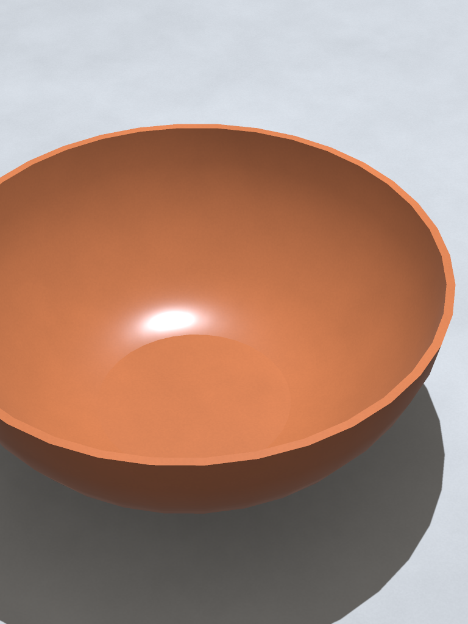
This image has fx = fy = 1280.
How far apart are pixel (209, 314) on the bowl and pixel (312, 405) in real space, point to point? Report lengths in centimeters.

The distance is about 6.4 cm.

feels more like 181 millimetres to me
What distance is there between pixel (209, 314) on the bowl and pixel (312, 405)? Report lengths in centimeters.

Around 6.4 cm, point to point.

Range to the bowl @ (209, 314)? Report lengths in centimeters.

Roughly 51.4 cm from the viewpoint.

